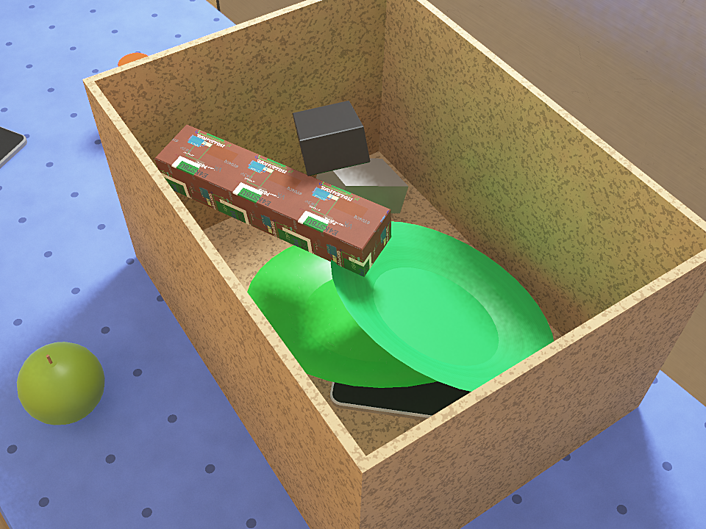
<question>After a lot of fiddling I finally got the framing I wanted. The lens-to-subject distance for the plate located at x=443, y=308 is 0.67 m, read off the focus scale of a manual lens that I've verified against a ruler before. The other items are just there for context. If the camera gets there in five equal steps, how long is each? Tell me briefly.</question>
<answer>That would be 0.134 m.</answer>
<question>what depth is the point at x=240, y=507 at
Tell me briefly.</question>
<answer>The depth is 0.646 m.</answer>
